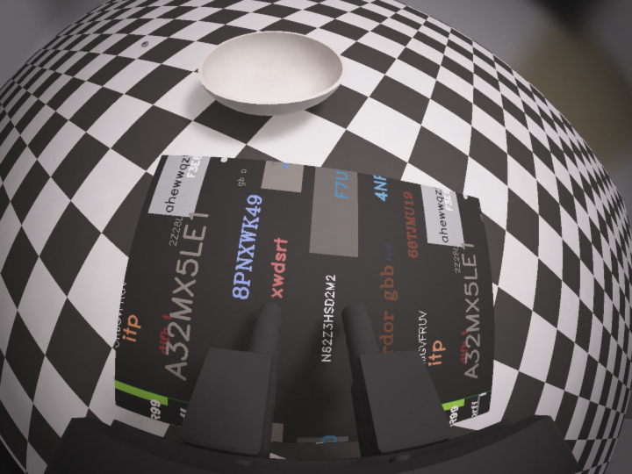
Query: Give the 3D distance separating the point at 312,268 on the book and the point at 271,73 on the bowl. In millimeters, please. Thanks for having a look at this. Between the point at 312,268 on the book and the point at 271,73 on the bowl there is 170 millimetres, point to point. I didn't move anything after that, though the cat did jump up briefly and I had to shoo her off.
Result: 170 millimetres
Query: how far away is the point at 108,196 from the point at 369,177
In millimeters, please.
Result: approximately 177 millimetres
